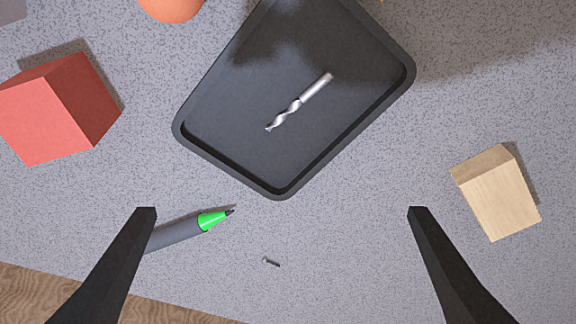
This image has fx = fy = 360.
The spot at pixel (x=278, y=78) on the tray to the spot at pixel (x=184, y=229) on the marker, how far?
Around 15.7 centimeters, point to point.
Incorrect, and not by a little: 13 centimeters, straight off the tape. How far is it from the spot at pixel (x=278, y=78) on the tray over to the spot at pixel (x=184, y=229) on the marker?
Straight line: 13 centimeters.
